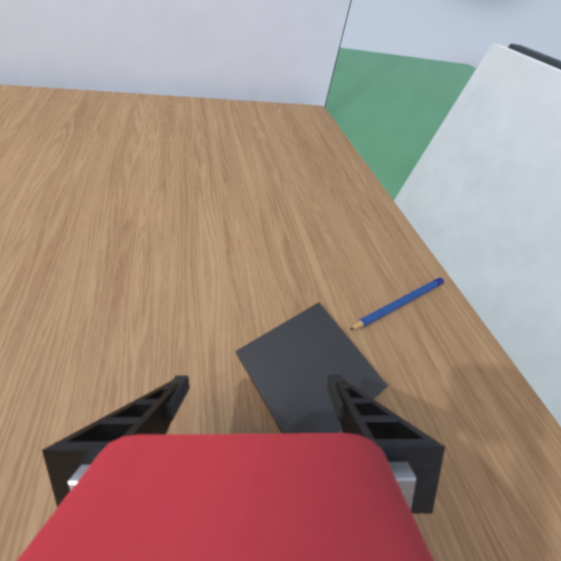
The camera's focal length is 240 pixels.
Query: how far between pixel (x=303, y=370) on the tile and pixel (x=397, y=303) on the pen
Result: 0.109 metres
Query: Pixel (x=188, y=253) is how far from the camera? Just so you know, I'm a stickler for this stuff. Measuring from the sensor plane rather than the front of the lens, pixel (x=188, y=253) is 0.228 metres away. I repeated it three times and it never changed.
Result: 0.228 metres
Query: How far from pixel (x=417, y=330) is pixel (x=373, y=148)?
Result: 2.021 metres
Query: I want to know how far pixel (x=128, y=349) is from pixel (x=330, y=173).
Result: 0.319 metres
